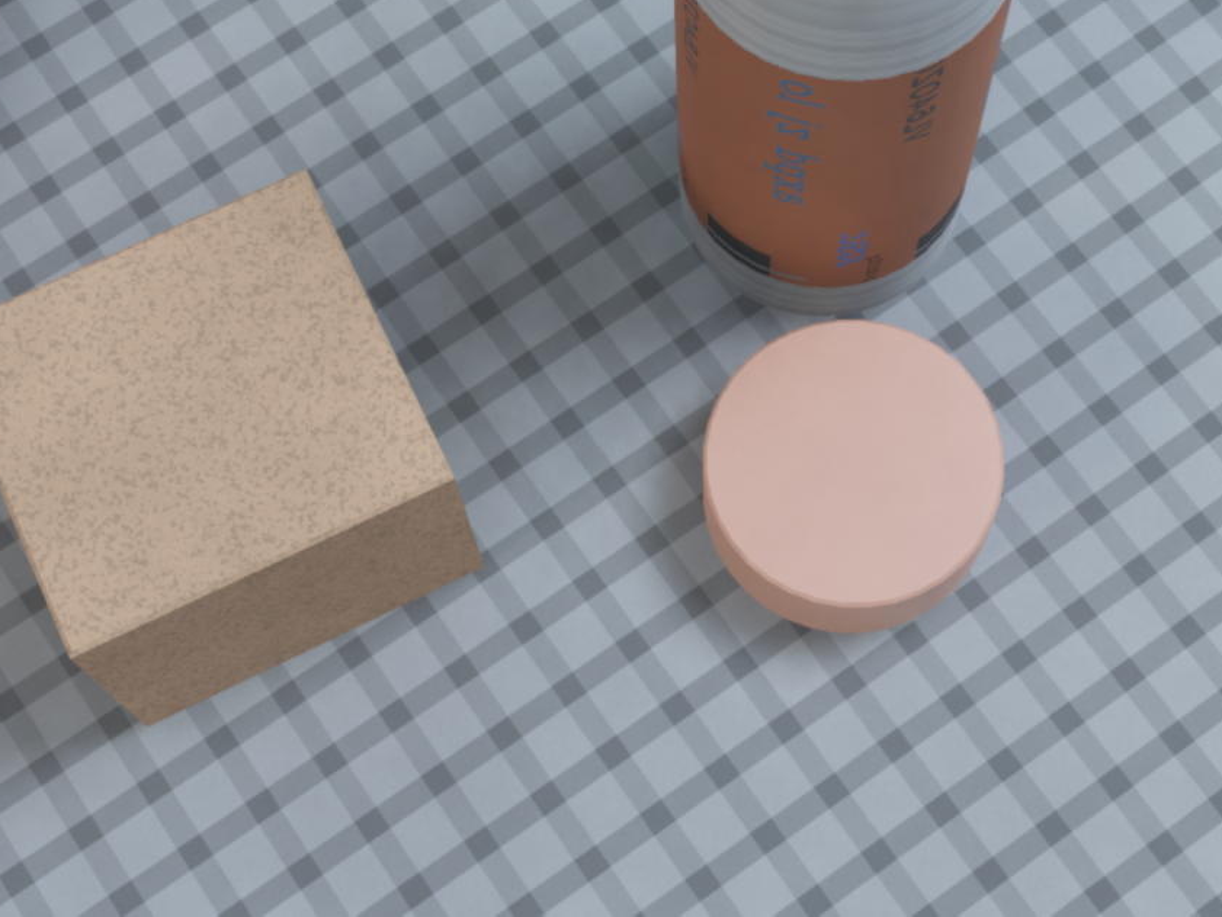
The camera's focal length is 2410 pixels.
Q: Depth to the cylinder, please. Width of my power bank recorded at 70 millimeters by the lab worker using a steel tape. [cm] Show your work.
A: True size ≈ 5.2 cm
Edges: (703, 476), (1003, 476)
Size in pixels = 1003 - 703 = 300 px
Distance from the camera = focal length * true size / size in pixels = 2410 * 5.2 / 300 = 41.8 cm
